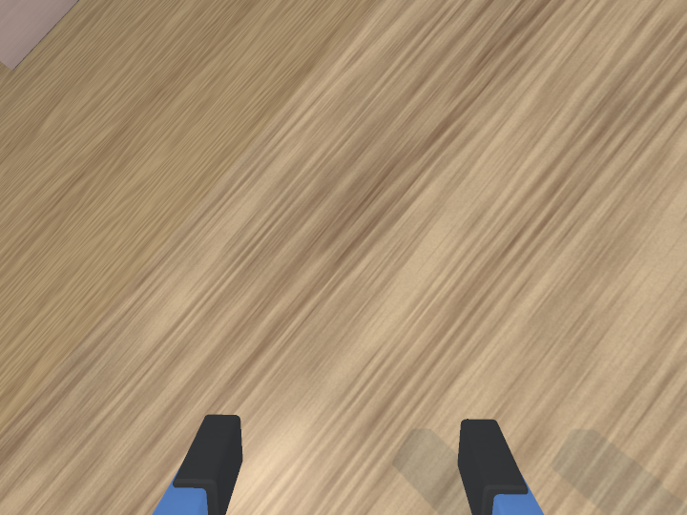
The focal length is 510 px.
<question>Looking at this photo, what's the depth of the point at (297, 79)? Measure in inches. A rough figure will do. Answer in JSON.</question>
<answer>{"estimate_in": 46}</answer>
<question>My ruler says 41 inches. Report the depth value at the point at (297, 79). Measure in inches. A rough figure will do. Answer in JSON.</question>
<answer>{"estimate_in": 41}</answer>
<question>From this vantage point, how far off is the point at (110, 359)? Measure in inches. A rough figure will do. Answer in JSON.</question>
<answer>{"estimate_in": 7}</answer>
